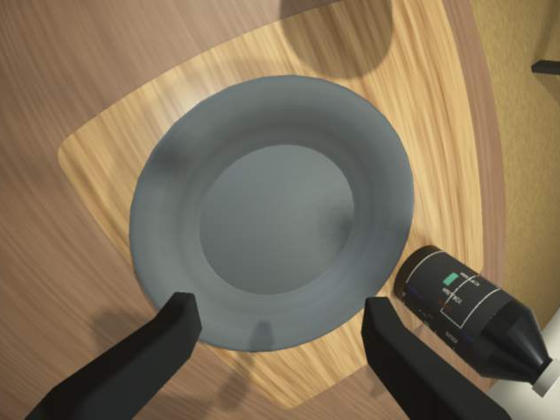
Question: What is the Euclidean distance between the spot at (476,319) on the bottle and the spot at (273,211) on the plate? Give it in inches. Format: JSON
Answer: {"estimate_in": 6.9}

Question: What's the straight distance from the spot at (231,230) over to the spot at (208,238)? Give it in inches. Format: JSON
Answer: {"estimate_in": 0.6}

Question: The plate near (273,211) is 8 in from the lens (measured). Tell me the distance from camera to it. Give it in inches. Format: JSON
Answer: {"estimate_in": 8}

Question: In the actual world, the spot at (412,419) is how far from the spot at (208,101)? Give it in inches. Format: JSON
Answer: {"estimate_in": 6.4}

